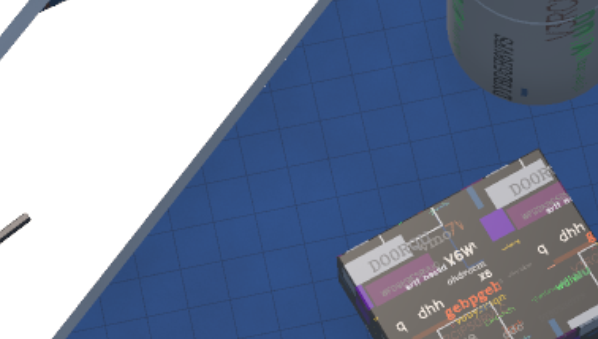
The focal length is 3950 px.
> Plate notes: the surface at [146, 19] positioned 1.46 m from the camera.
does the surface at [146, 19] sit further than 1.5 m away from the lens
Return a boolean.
false
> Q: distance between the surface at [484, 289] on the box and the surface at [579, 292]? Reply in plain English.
Straight line: 0.03 m.
